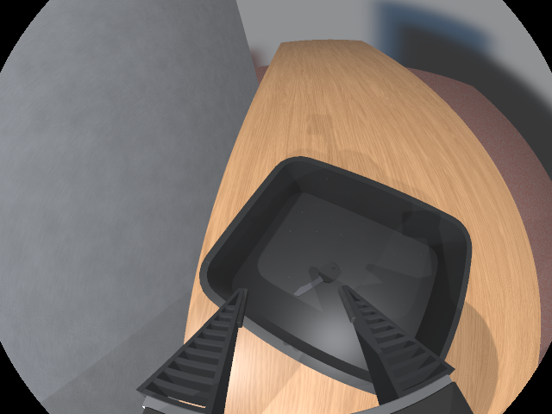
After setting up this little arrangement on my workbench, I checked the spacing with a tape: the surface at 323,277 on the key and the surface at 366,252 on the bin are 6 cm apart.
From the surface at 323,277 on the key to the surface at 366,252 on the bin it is 6 cm.
